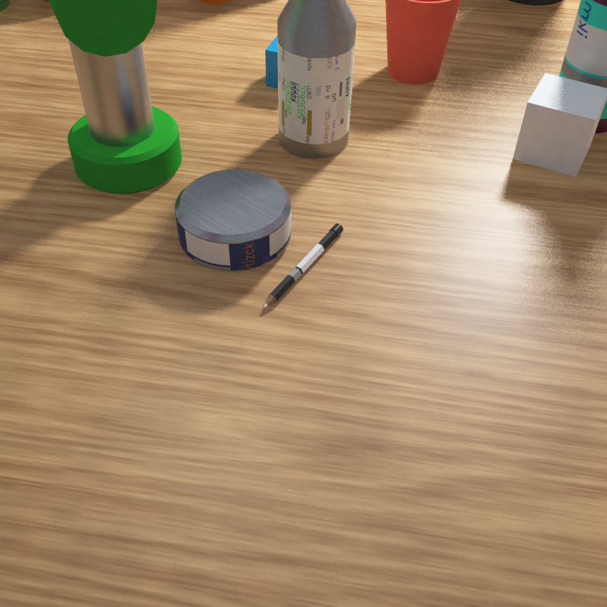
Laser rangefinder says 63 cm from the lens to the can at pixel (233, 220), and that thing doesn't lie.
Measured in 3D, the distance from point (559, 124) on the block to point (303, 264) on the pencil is 31 cm.
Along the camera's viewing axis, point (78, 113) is 82 cm out.
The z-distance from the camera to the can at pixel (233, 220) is 63 cm.
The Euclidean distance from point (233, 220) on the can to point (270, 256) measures 5 cm.
